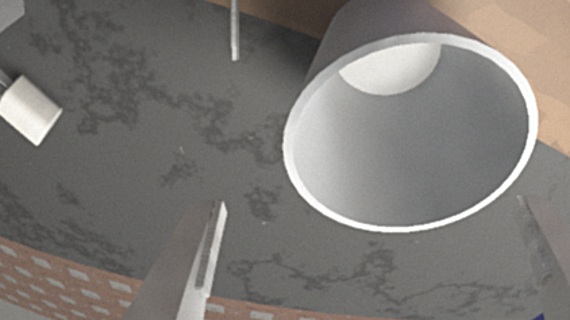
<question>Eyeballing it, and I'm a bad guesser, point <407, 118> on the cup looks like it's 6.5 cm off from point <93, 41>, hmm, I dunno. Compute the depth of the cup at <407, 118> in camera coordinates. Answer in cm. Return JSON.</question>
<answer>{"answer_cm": 17.6}</answer>
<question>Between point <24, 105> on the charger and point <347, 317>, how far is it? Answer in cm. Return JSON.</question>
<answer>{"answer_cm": 267.3}</answer>
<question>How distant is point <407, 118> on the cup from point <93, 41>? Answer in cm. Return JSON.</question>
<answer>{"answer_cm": 17.8}</answer>
